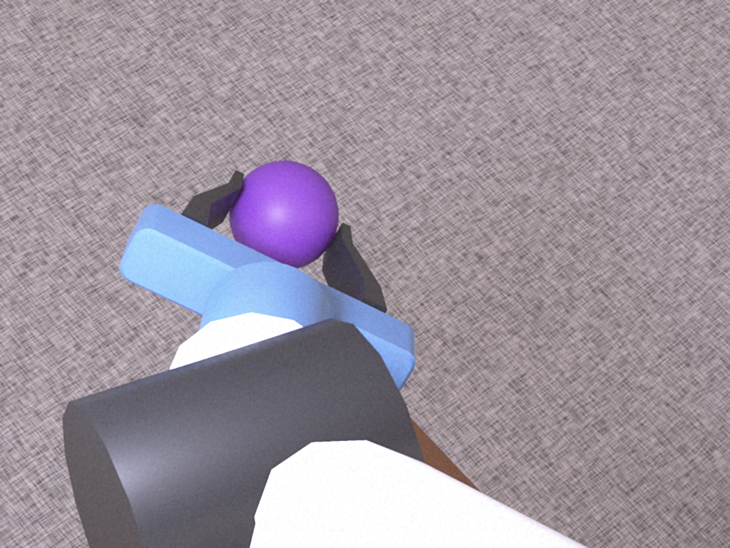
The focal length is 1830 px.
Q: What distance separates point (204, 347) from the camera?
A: 73.8 centimeters.
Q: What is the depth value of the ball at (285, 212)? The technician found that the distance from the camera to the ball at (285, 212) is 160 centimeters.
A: 160 centimeters.
